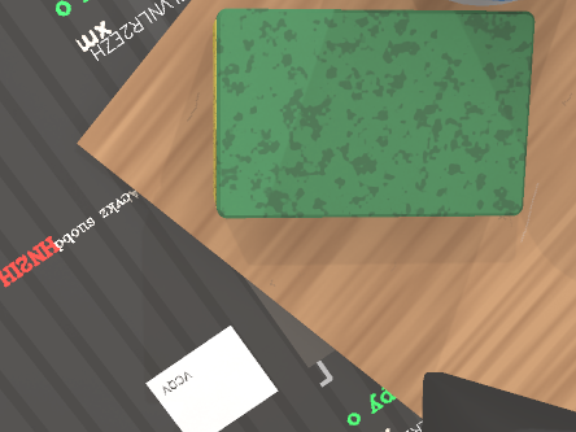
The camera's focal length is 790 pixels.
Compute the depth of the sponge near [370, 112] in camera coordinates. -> Around 21.4 centimetres
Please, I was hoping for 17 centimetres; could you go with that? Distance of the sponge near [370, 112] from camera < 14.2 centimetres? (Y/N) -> N
